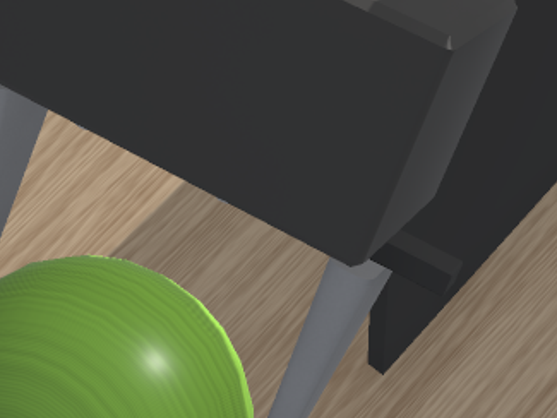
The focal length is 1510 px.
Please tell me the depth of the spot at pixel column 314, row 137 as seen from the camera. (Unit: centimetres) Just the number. 28.7
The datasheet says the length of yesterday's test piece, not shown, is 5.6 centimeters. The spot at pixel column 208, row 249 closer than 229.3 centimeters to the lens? Yes
